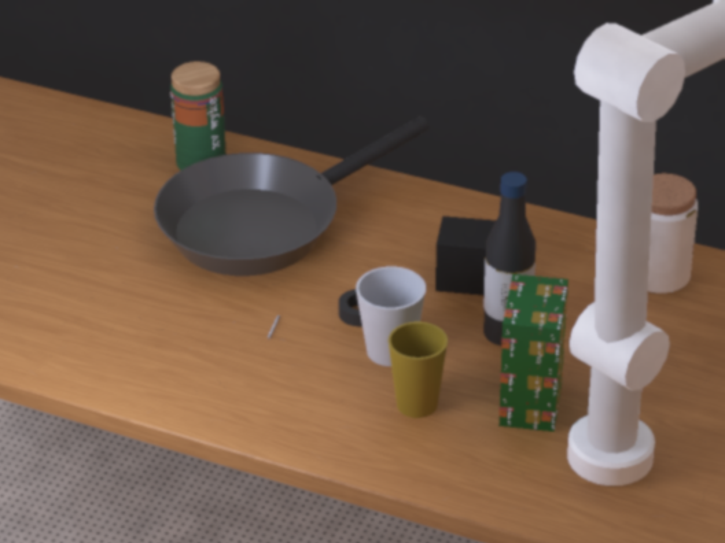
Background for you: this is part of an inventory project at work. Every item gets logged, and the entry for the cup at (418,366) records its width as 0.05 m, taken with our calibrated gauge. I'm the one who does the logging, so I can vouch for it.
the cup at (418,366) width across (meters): 0.05
